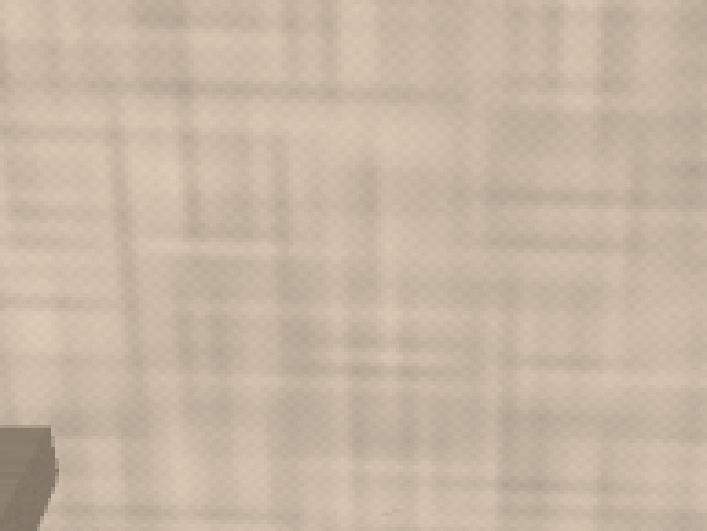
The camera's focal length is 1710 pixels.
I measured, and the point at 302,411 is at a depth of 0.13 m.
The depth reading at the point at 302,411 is 0.13 m.
